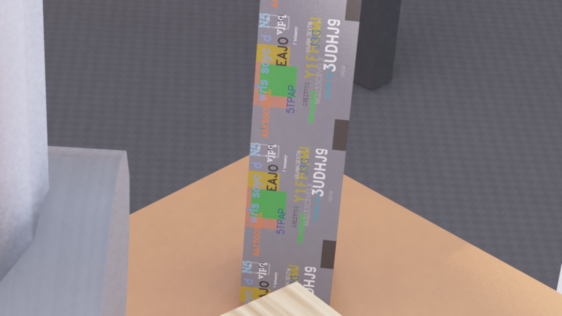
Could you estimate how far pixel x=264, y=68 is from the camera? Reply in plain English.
Depth: 685 mm.
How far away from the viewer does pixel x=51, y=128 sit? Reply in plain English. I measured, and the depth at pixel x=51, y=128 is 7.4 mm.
7.4 mm can't be right. It looks like about 2251 mm.
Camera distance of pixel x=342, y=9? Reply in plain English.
About 668 mm.
